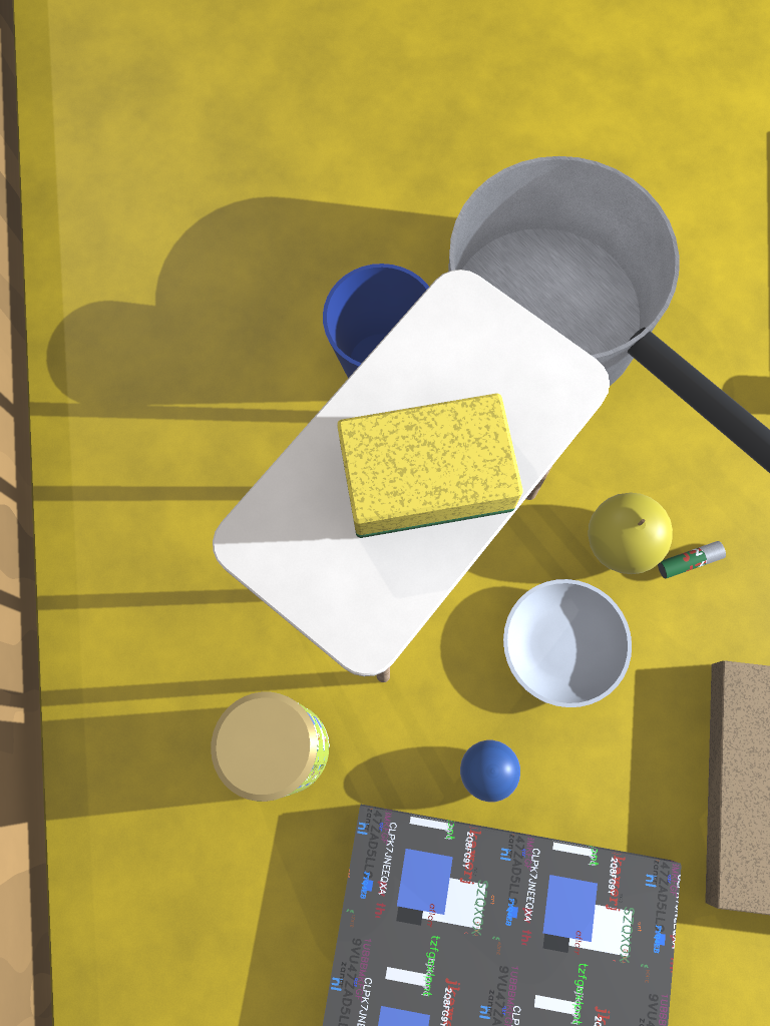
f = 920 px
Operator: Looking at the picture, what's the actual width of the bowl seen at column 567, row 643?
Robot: 3.7in.
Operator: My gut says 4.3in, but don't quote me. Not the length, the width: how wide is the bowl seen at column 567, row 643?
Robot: 3.7in.
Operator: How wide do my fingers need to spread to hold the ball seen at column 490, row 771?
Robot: 1.6in.
